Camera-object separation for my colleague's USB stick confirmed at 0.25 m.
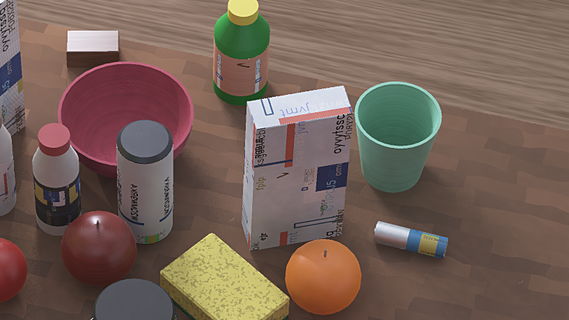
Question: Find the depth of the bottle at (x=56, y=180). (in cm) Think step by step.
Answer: Physical span ≈ 4.4 cm
Endpoints: (33, 180), (79, 177)
Span in the image = √((79 − 33)² + (180 − 177)²) = 46 px
Focal length ≈ 2310 px
Distance = focal length × physical span ÷ span in the image = 2310 × 4.4 ÷ 46 = 221.0 cm
